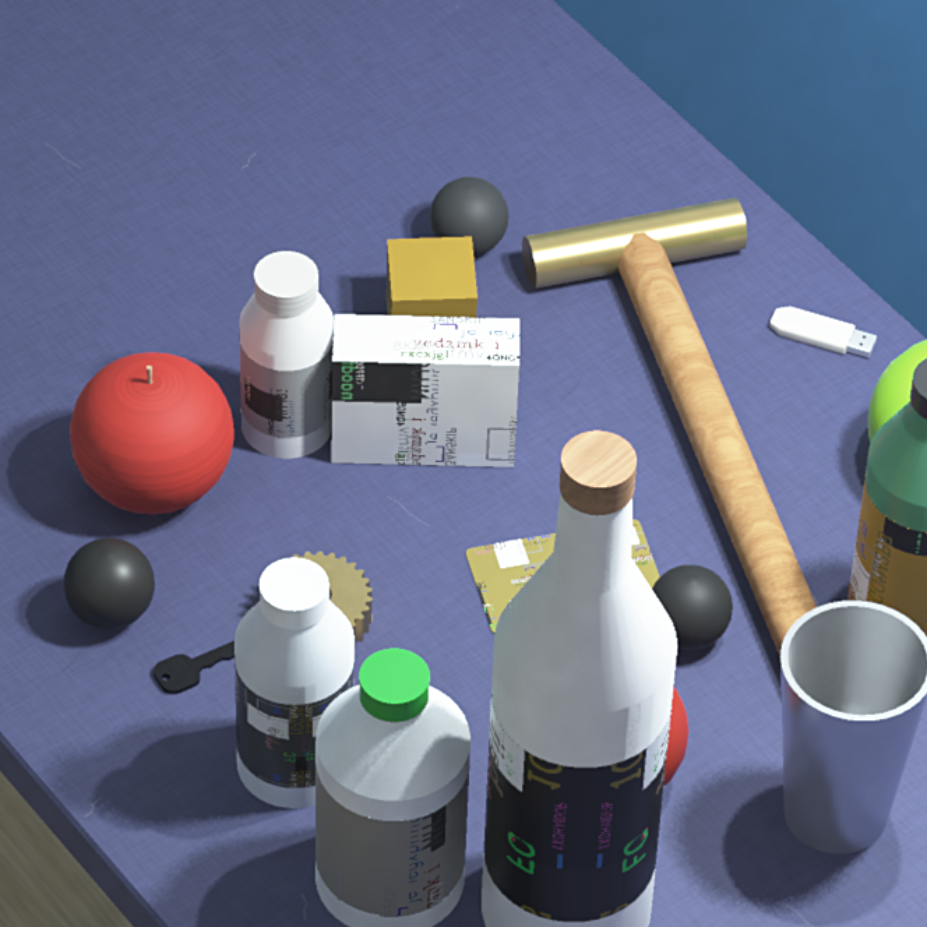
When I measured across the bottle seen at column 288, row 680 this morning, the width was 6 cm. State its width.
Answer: 6 cm.
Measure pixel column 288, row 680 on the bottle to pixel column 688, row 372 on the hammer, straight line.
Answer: Approximately 37 cm.
